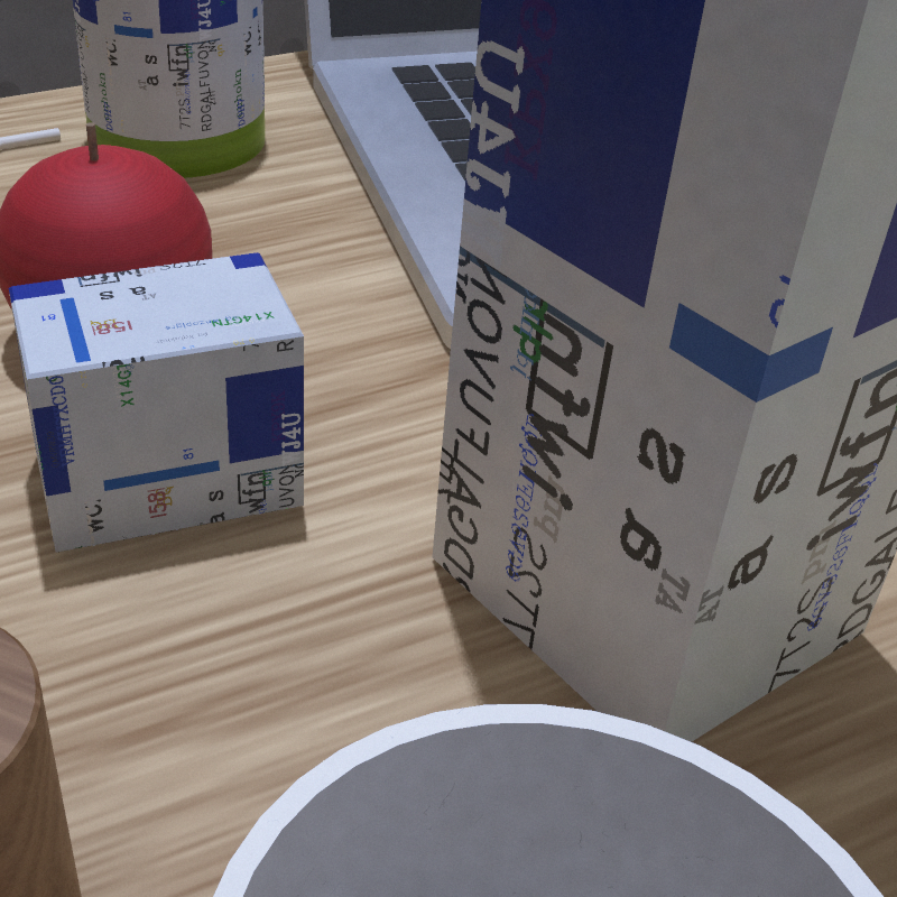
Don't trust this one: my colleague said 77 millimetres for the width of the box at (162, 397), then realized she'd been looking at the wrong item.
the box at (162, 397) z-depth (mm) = 285
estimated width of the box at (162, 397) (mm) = 64
